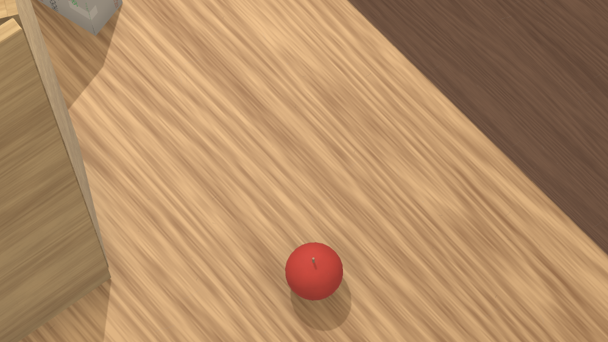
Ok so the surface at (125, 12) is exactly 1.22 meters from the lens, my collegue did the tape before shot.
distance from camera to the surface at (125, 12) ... 1.22 meters
